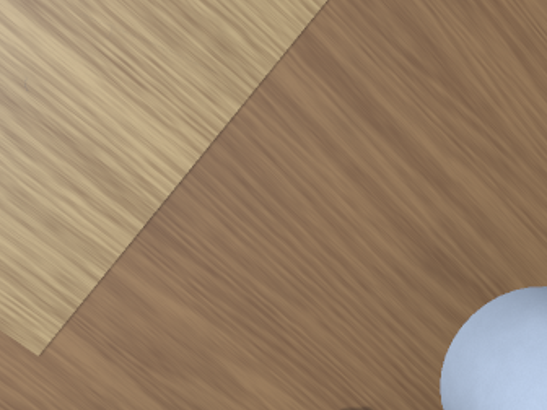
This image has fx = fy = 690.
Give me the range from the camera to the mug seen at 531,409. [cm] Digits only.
22.7
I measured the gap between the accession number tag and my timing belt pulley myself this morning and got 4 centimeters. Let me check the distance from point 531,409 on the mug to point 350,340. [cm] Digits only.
7.7
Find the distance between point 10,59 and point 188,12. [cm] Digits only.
6.4
